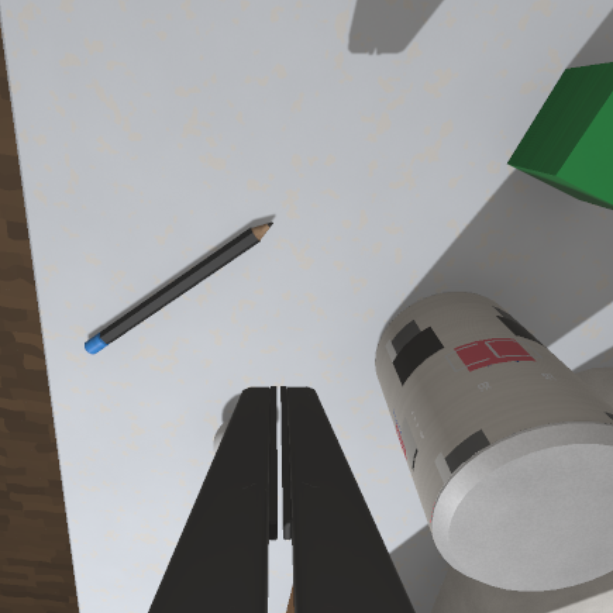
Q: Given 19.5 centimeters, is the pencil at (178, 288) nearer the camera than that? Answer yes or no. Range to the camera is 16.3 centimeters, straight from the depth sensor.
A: yes
